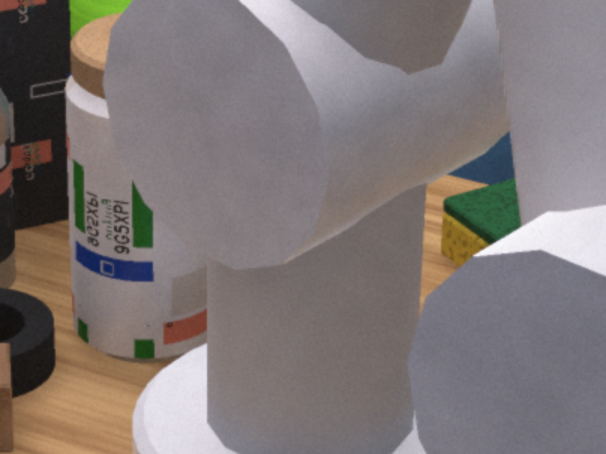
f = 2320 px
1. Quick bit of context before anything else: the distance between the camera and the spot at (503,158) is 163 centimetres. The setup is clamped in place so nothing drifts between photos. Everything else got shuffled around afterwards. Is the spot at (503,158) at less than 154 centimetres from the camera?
no
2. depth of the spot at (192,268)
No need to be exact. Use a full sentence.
Relative to the camera, the spot at (192,268) sits at a depth of 102 centimetres.
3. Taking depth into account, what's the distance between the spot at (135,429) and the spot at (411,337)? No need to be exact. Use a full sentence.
The vector from the spot at (135,429) to the spot at (411,337) has a length of 12 centimetres.
